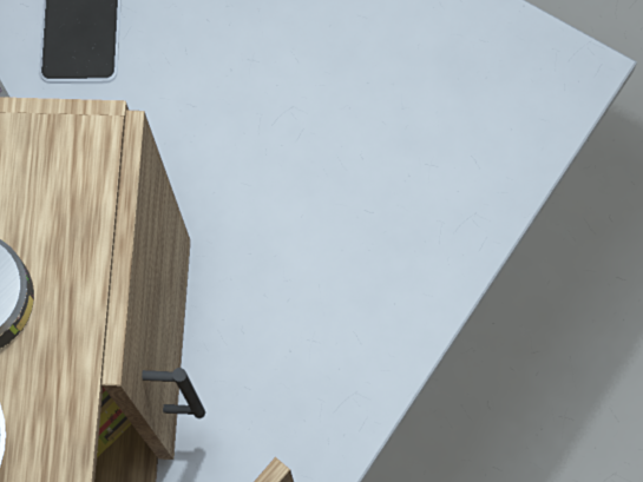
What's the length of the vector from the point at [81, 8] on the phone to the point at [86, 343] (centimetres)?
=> approximately 53.3 centimeters
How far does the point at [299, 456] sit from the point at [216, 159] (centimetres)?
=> approximately 29.8 centimeters
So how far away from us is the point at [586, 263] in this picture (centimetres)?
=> approximately 227.5 centimeters
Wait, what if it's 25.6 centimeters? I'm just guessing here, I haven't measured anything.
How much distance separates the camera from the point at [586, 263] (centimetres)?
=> approximately 227.5 centimeters
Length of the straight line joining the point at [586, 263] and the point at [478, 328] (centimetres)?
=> approximately 17.8 centimeters
